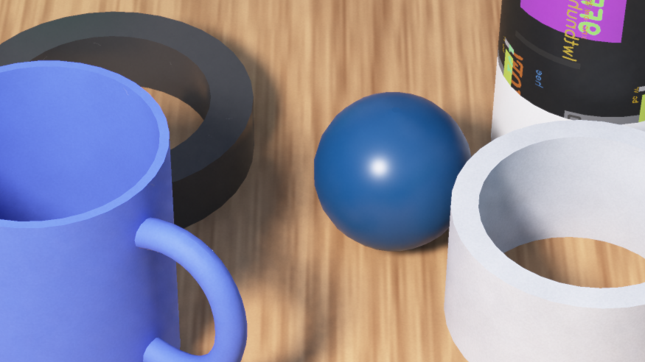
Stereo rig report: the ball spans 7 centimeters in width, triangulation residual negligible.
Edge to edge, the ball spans 7 centimeters.
